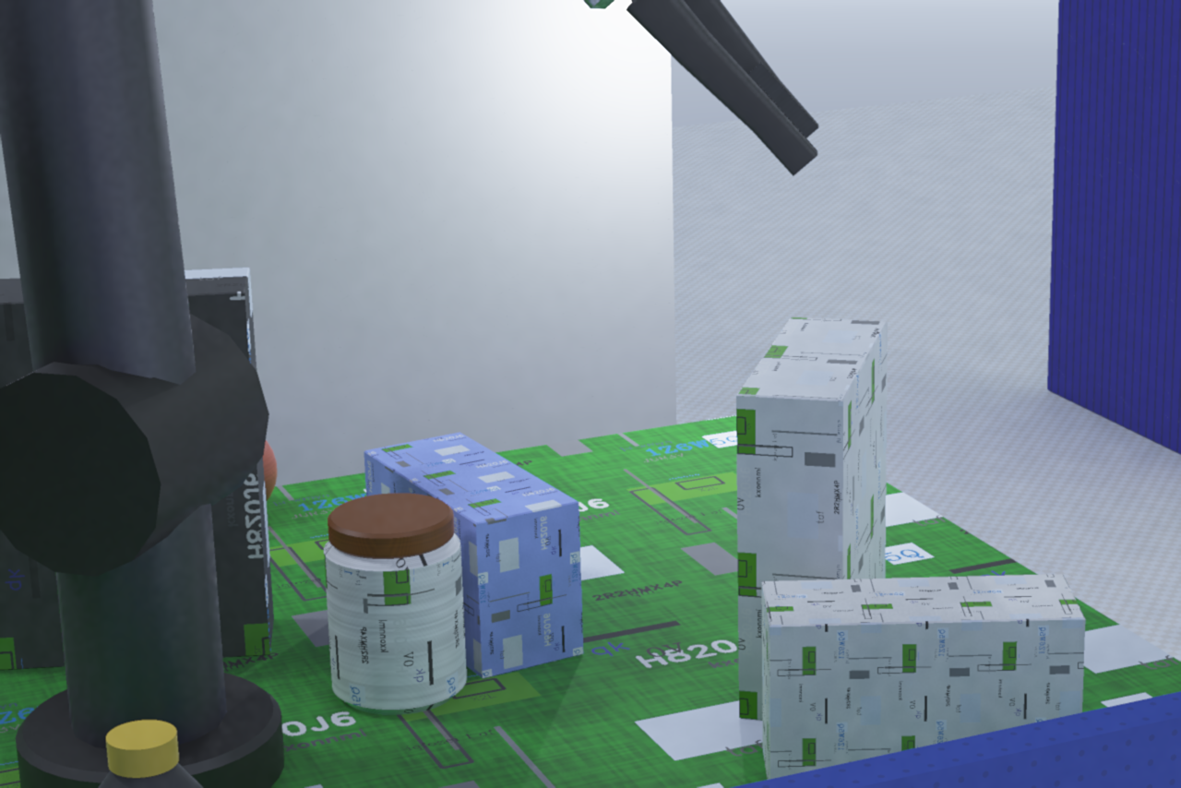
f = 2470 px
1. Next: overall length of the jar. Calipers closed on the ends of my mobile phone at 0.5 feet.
0.4 feet
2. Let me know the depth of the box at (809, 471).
4.3 feet
